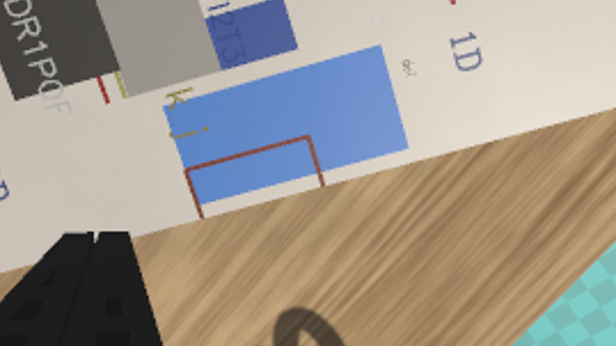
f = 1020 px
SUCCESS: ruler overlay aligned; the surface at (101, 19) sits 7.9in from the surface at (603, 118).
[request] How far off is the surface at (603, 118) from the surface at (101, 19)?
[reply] I get 7.9in.
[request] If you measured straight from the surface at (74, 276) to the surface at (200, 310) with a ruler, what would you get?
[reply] 12.7in
